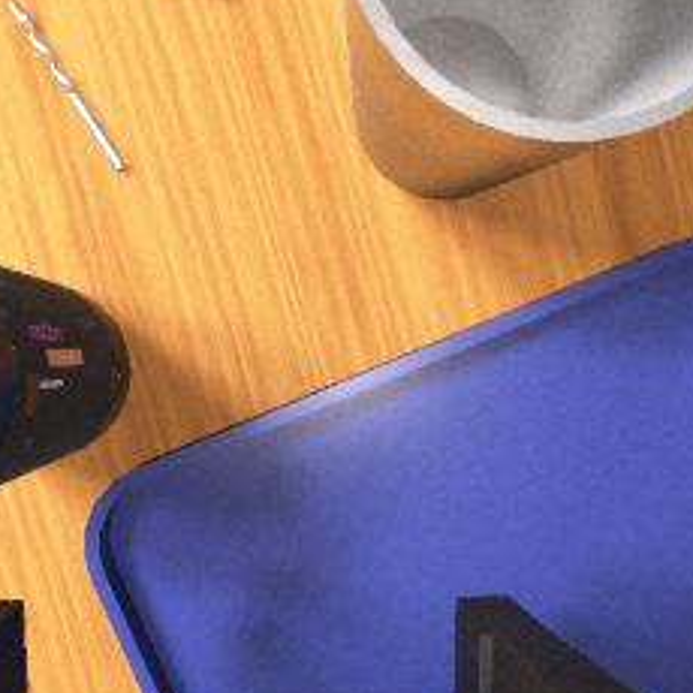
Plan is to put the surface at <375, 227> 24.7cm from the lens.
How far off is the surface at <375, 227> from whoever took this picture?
22cm
